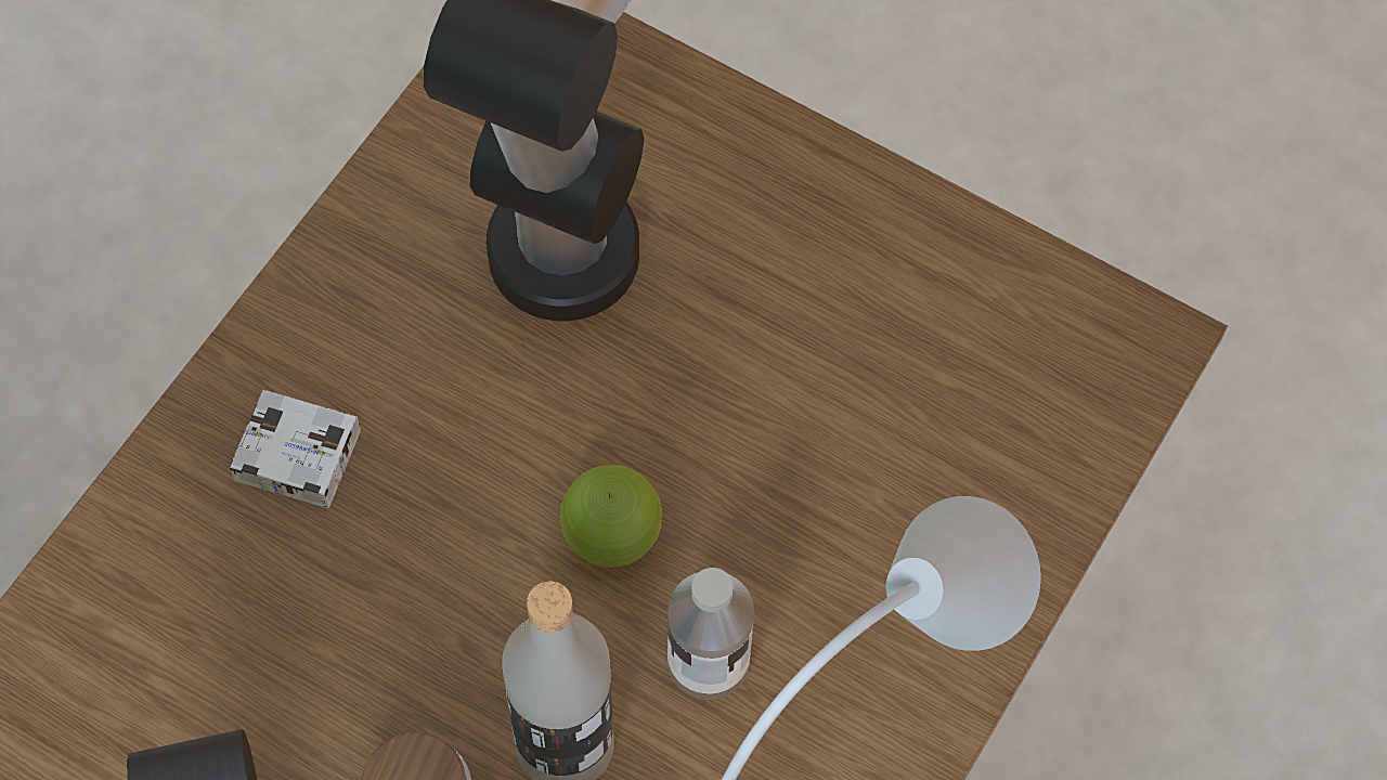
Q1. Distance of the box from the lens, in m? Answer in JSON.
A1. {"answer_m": 1.96}

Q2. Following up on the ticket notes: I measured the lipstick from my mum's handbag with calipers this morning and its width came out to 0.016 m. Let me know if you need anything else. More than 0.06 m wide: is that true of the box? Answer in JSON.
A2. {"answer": true}

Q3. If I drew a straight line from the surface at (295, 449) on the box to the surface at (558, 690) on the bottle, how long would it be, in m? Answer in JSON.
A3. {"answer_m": 0.39}

